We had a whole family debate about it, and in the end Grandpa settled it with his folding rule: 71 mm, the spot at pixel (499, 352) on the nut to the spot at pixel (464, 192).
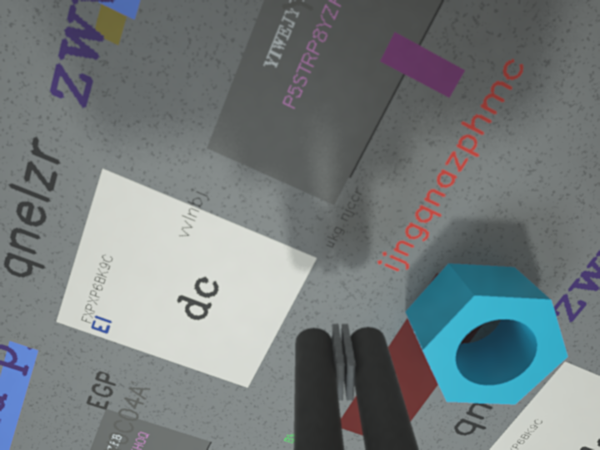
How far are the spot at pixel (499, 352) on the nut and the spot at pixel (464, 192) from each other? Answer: Based on your figure, 71 mm.
